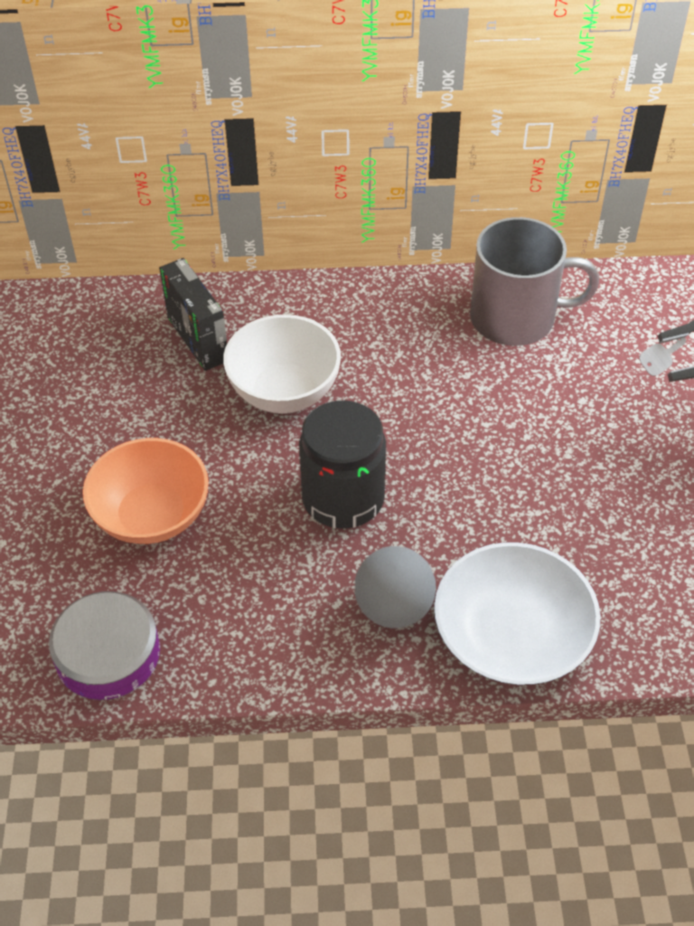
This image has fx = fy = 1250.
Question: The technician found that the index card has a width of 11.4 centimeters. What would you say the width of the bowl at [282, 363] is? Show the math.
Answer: Depth ≈ 117.7 cm
Opposite edges: (224, 363), (339, 363)
Size in pixels = 339 − 224 = 115 px
True size = depth × size in pixels ÷ focal length = 117.7 × 115 ÷ 1250 = 10.8 cm
